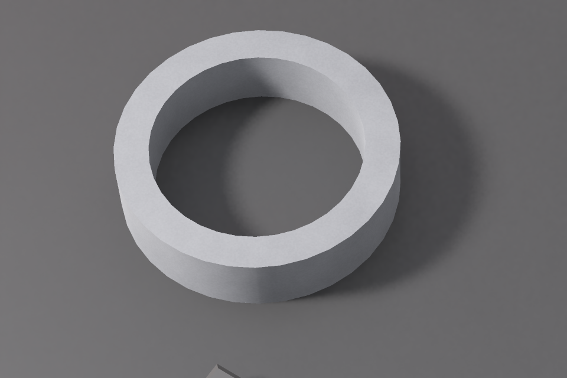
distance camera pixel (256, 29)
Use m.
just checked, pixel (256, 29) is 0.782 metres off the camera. 0.782 metres
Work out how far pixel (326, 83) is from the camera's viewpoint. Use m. 0.744 metres
